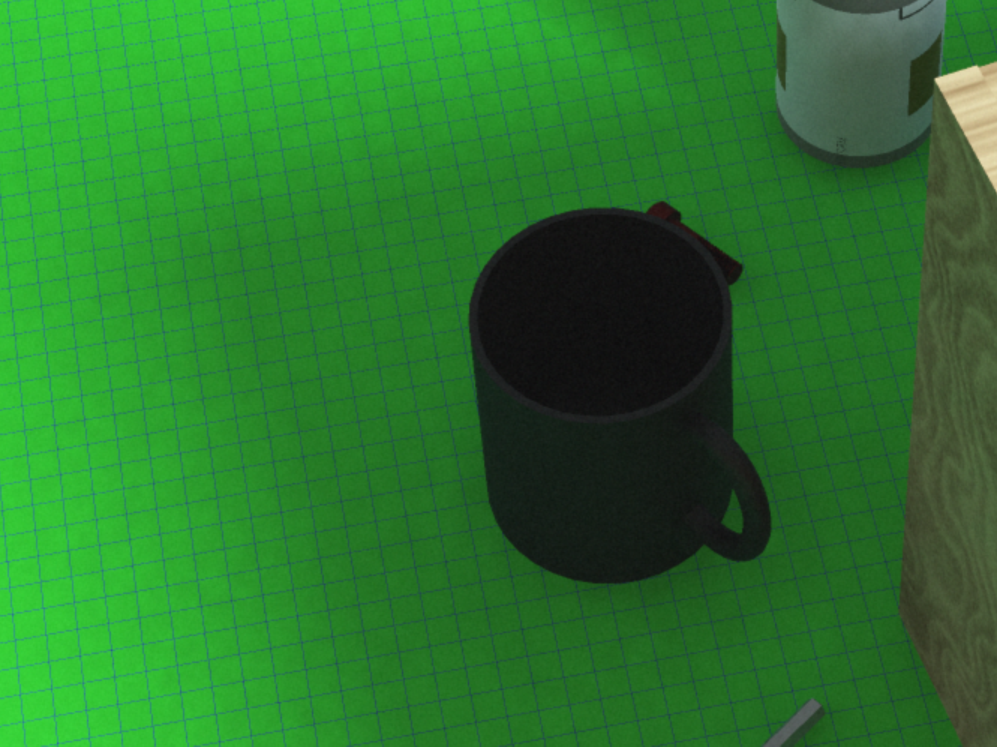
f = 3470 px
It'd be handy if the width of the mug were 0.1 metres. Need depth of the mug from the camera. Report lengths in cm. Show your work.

True span ≈ 8.9 cm
Edges: (480, 418), (732, 372)
Apparent span = √((732 − 480)² + (418 − 372)²) = 256 px
Depth = focal length × true span ÷ apparent span = 3470 × 8.9 ÷ 256 = 120.6 cm
